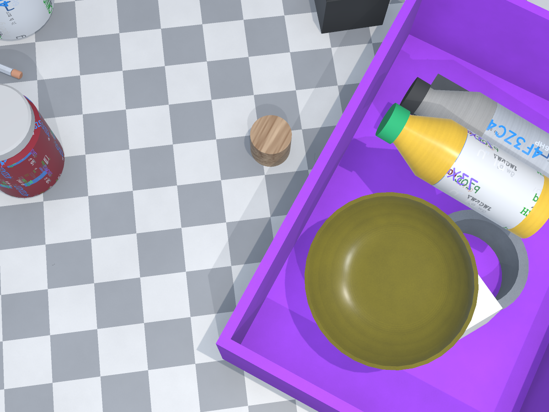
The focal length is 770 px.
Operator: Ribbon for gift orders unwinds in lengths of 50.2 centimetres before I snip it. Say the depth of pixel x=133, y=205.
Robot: 72.4 centimetres
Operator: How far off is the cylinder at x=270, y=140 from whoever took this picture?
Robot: 70.9 centimetres
